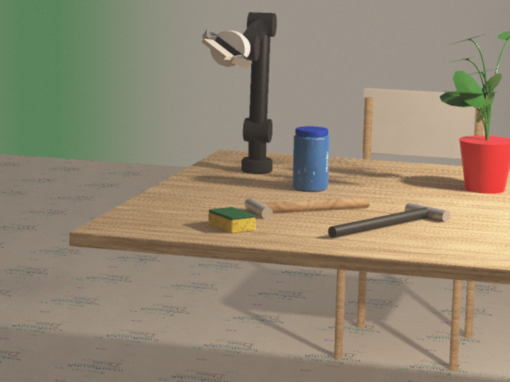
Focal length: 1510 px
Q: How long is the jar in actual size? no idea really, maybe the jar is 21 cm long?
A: 16 cm
